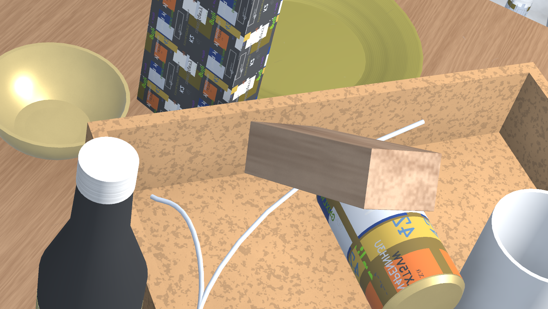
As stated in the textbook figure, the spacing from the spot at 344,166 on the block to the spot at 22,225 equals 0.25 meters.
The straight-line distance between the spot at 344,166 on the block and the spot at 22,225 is 0.25 meters.
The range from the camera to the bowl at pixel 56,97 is 0.87 meters.
